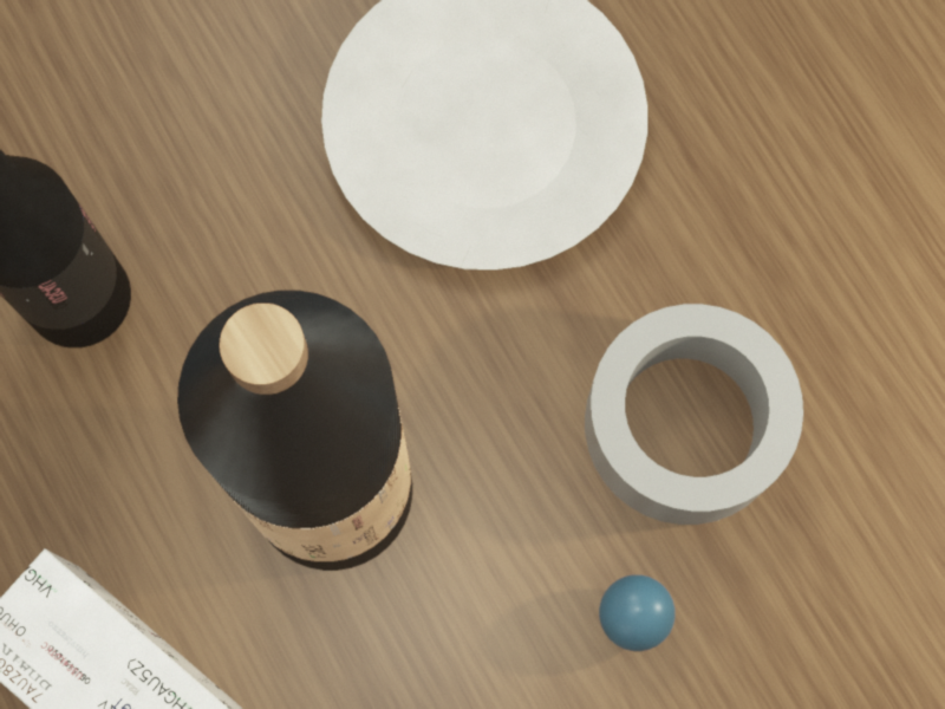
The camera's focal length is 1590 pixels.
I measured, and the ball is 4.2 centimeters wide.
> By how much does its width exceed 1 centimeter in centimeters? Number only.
3.2
